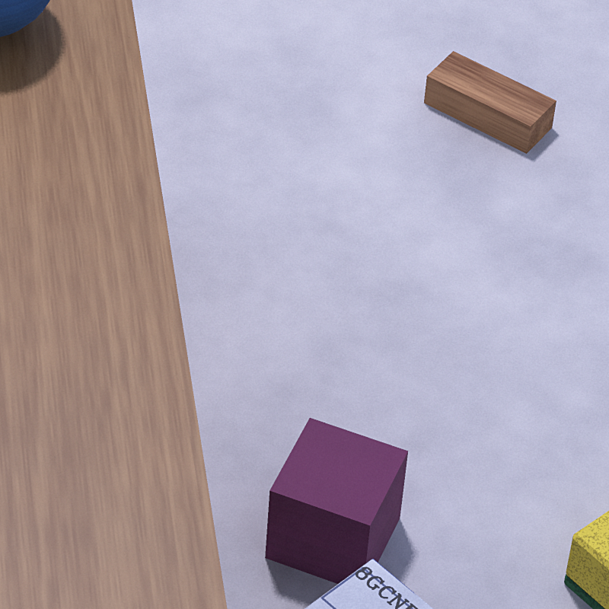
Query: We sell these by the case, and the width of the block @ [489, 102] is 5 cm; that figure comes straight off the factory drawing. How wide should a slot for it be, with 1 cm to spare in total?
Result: 6 cm
